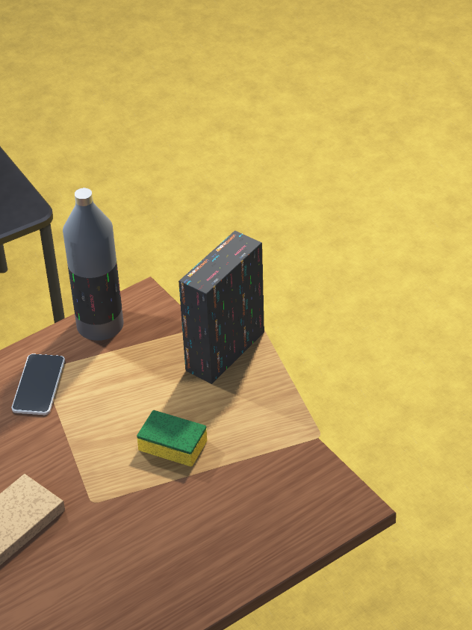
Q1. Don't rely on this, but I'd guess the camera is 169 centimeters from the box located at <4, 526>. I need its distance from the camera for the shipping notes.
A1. The distance from the camera to the box located at <4, 526> is 237 centimeters.

